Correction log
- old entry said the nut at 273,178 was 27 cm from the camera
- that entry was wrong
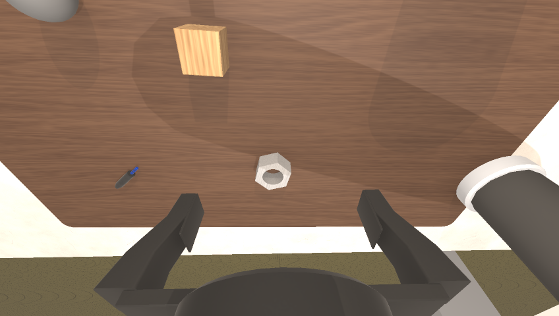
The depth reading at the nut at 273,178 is 26.5 cm.
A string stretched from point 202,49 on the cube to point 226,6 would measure 4.3 cm.
